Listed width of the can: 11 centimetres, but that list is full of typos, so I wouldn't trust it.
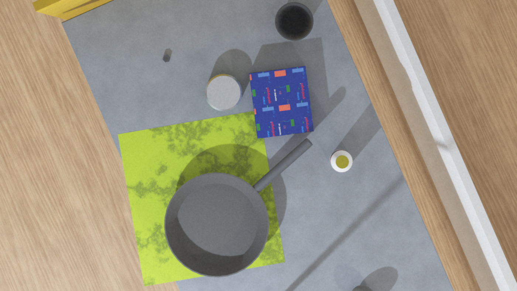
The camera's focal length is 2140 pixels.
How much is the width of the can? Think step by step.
Depth ≈ 487.4 cm
Endpoints: (205, 92), (242, 92)
Span in the image = 242 − 205 = 37 px
True span = depth × span in the image / focal length = 487.4 × 37 / 2140 = 8.4 cm
